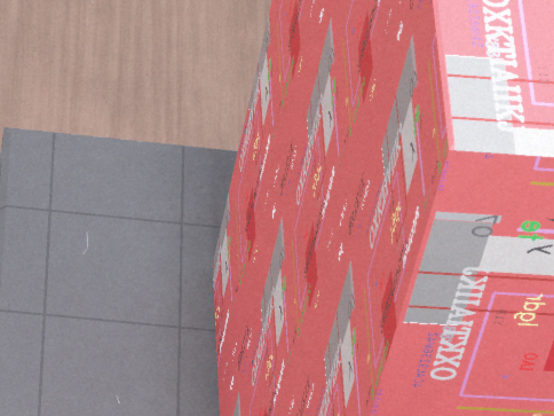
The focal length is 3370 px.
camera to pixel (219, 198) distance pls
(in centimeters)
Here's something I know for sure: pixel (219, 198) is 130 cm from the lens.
130 cm

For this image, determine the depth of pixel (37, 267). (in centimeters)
roughly 126.4 cm

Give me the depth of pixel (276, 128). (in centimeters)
roughly 113.8 cm

